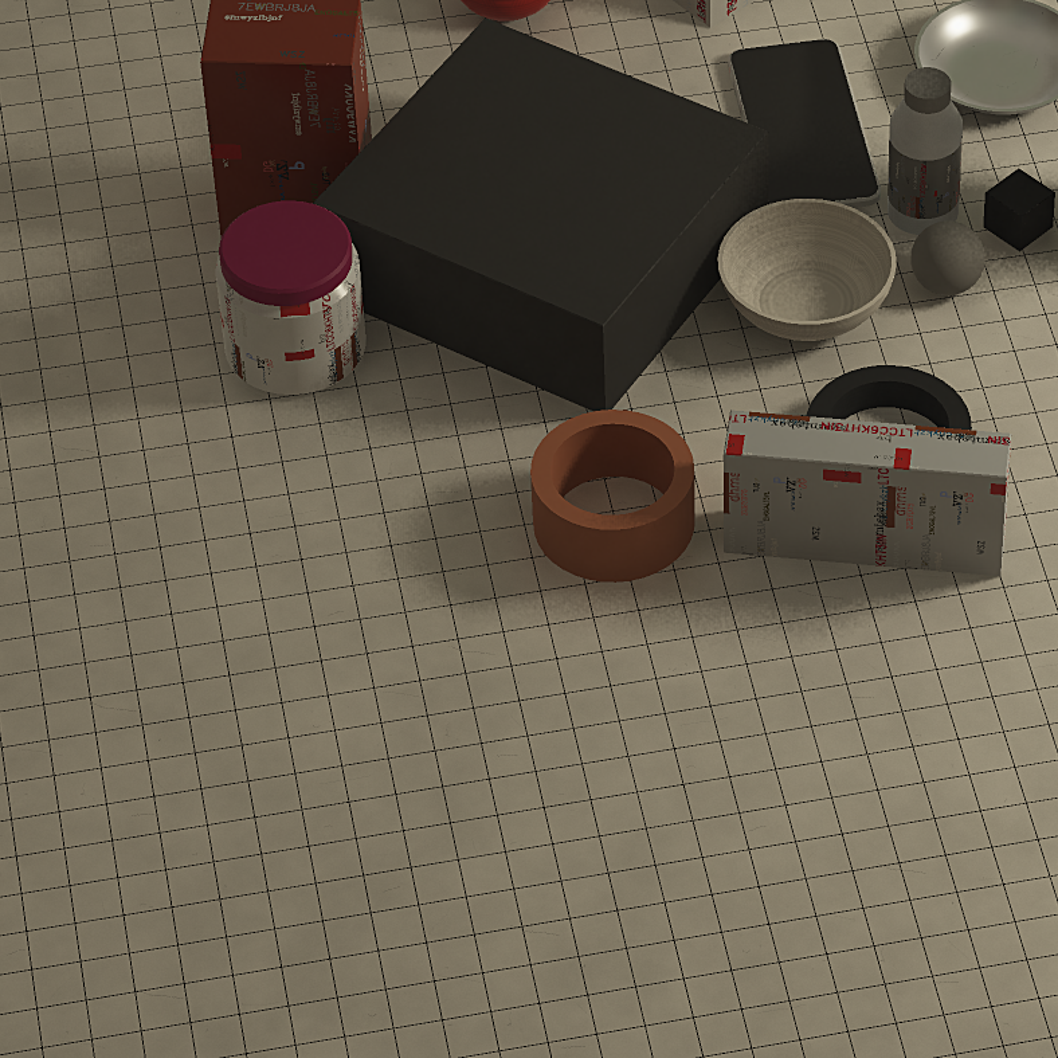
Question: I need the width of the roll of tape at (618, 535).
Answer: 0.1 metres

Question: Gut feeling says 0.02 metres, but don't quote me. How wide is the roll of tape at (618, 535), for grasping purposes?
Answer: 0.1 metres

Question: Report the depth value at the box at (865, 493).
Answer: 2.81 metres

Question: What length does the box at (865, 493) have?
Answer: 0.17 metres

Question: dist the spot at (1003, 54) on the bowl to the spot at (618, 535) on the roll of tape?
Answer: 0.54 metres

